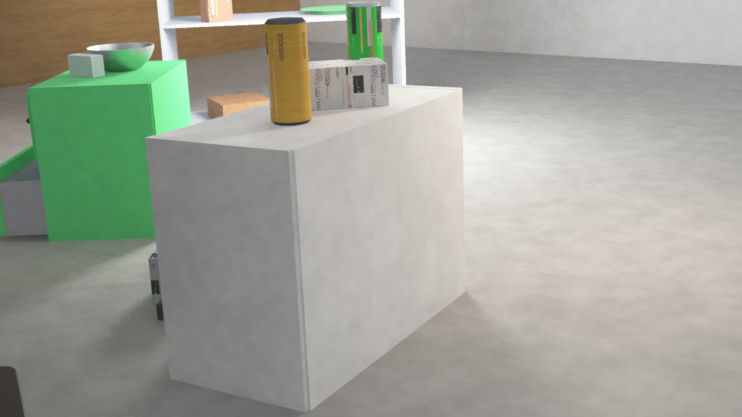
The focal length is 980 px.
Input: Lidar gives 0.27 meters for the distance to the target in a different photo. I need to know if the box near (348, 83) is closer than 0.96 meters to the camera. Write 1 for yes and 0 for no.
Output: 0
